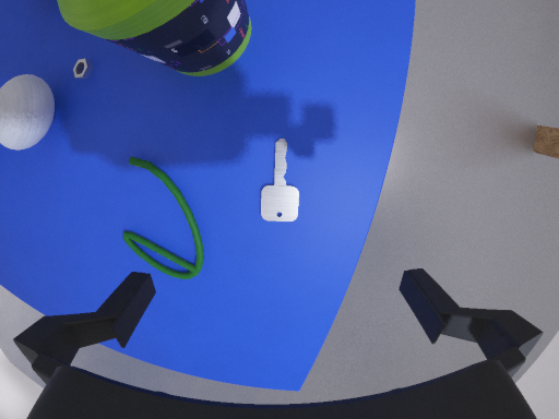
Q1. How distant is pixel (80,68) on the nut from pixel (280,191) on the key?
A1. 8 in.

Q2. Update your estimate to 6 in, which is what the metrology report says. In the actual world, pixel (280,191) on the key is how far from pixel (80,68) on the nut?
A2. 6 in.

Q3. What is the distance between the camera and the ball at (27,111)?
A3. 3 in.

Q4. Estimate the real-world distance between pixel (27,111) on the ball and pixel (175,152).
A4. 4 in.

